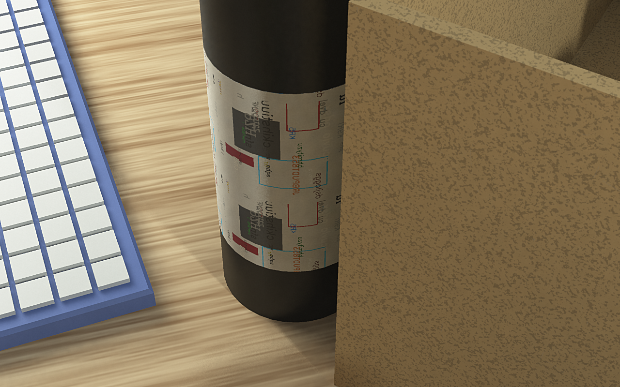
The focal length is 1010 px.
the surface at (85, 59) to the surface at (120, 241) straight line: 18 centimeters
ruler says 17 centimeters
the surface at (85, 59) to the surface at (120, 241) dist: 17 centimeters
